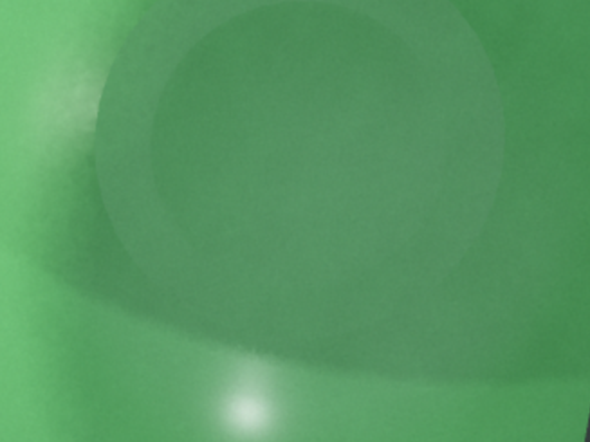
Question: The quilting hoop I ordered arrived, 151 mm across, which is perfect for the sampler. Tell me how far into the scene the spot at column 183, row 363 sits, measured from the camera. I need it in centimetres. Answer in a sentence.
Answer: Along the camera's viewing axis, the spot at column 183, row 363 is 19 centimeters out.

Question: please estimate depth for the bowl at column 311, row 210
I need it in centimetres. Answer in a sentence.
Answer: Along the camera's viewing axis, the bowl at column 311, row 210 is 19 centimeters out.

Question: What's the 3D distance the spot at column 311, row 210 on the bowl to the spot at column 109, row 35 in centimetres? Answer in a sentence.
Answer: Measured point to point, the spot at column 311, row 210 on the bowl and the spot at column 109, row 35 are 4.2 centimeters apart.

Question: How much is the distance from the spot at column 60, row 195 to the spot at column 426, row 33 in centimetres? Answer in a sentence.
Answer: As the crow flies, the spot at column 60, row 195 to the spot at column 426, row 33 is 6 centimeters.

